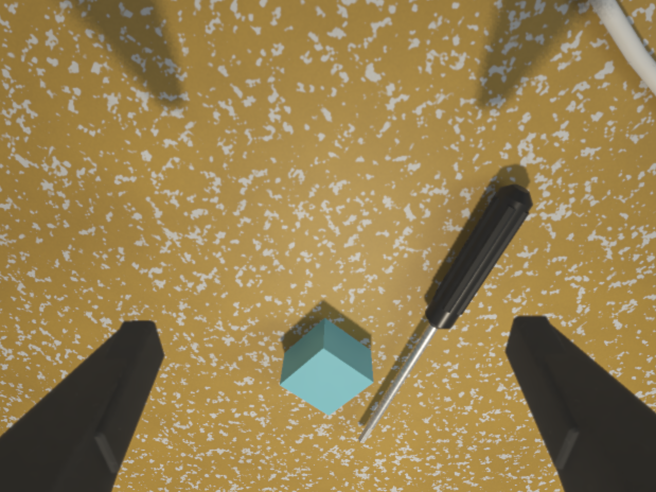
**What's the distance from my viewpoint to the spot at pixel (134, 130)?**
About 5.5 inches.

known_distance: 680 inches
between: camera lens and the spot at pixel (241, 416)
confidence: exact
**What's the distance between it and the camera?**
680 inches can't be right. It looks like about 8 inches.

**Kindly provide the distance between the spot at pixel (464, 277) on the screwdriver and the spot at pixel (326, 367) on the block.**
Around 2.3 inches, point to point.

